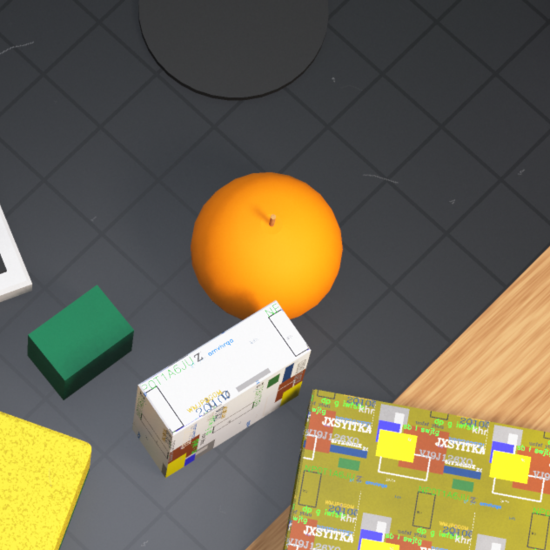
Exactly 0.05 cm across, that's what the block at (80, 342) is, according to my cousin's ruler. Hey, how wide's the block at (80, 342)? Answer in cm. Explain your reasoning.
0.05 cm can't be right, so I'll go by the picture.
Depth ≈ 167.4 cm
Edges: (41, 371), (119, 313)
Apparent span = √((119 - 41)² + (371 - 313)²) = 97 px
Focal length ≈ 3500 px
Physical span = depth · apparent span / focal length = 167.4 · 97 / 3500 = 4.6 cm
